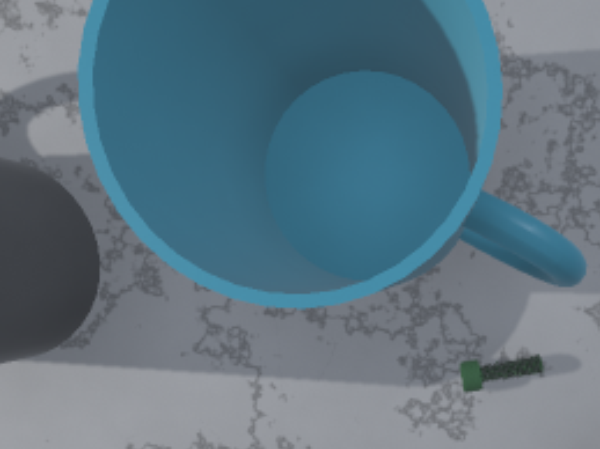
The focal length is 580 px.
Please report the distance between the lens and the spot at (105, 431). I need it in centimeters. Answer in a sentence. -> I'd say 25.4cm.
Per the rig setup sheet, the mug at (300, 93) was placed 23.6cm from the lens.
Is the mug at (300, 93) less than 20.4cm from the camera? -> no
